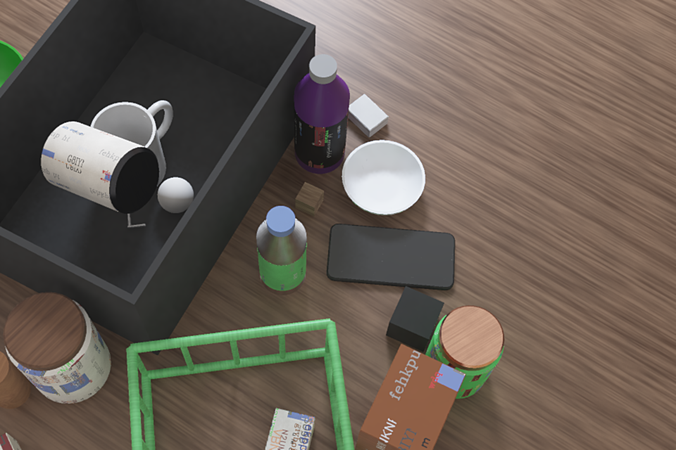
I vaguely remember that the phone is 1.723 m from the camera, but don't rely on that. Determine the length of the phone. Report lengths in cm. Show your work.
Depth: about 112.3 cm
Edges: (328, 251), (454, 262)
Apparent size = sqrt((454 - 328)^2 + (262 - 251)^2) = 126 px
Focal length: about 940 px
True size = depth * apparent size / focal length = 112.3 * 126 / 940 = 15.1 cm
